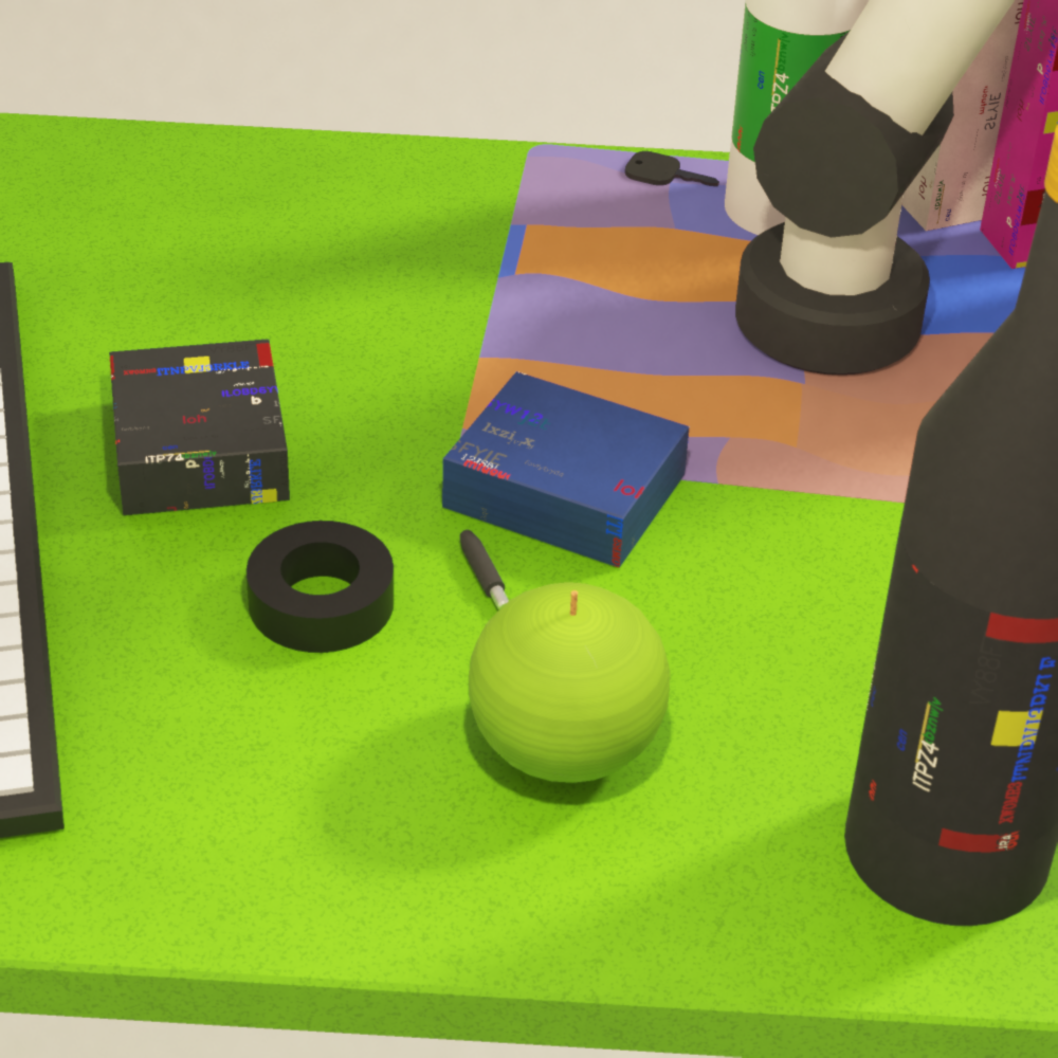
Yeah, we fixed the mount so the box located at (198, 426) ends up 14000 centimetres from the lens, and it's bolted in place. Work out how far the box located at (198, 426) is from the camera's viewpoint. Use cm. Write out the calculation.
14000 centimetres can't be right, so I'll go by the picture.
True size ~ 7.1 cm
Edge pixels: (115, 433), (282, 418)
Size in pixels = sqrt((282 - 115)**2 + (433 - 418)**2) = 168 px
Focal length ~ 2270 px
Distance = focal length * true size / size in pixels = 2270 * 7.1 / 168 = 95.9 cm
